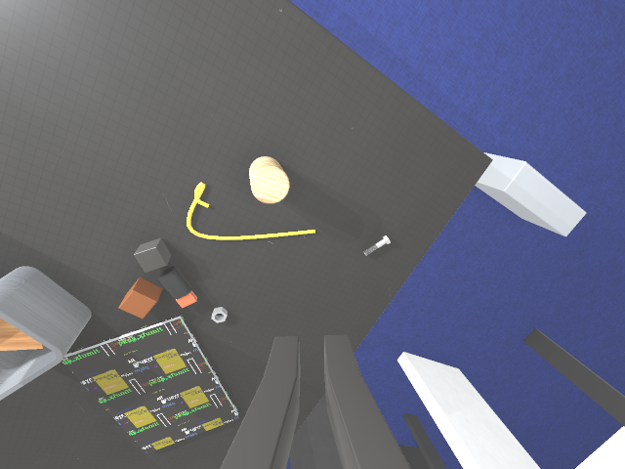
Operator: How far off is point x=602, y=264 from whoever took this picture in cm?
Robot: 186.4
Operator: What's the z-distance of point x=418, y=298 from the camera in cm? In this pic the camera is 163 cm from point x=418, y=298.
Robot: 163
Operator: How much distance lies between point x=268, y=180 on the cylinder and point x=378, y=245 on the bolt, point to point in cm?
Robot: 20.6
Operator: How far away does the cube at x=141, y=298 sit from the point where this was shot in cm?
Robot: 36.4
